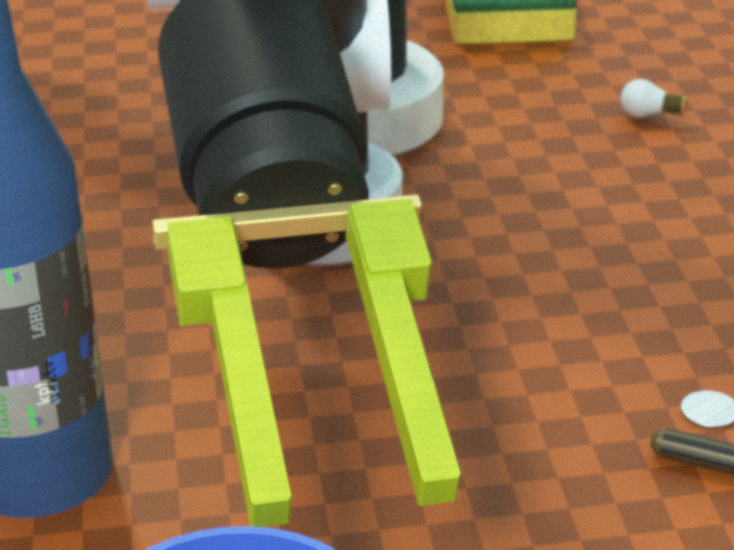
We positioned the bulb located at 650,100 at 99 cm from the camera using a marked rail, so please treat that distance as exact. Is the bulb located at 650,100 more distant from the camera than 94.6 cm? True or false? True
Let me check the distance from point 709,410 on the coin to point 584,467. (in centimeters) 7.1 cm
